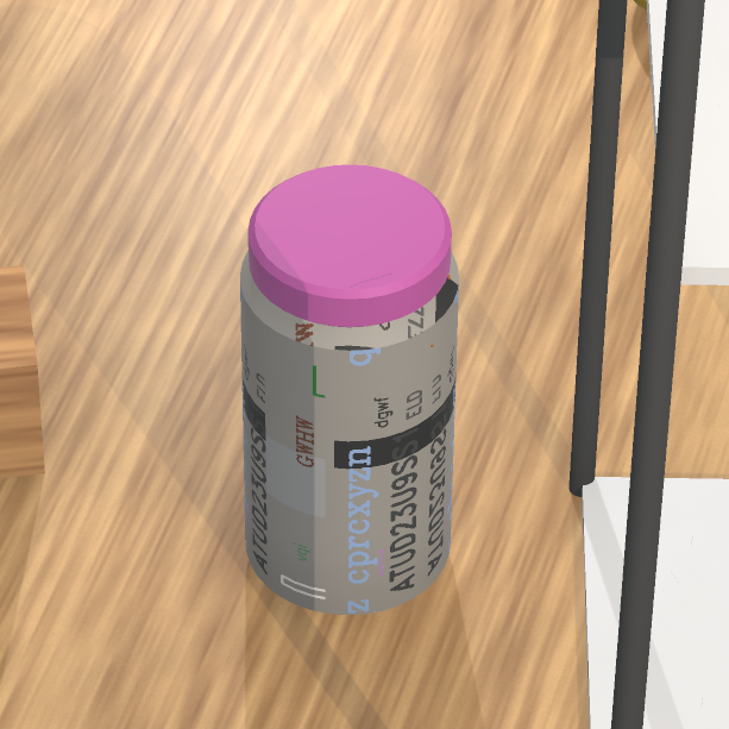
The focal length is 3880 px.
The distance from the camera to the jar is 115.5 cm.
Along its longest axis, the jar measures 14.6 cm.
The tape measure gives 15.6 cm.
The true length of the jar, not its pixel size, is 15.6 cm.
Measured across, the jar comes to 6.9 cm.
